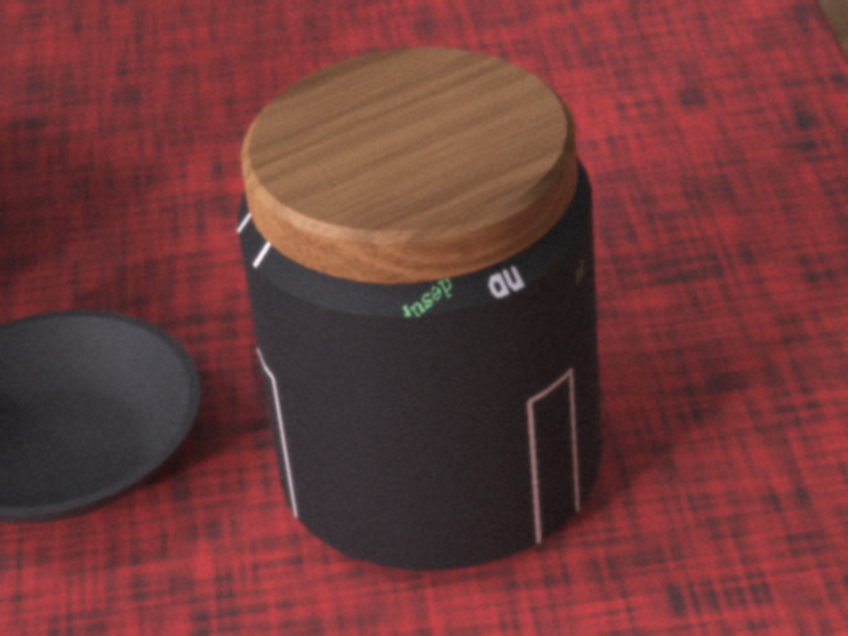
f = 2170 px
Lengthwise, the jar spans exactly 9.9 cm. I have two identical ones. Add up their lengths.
19.8 cm
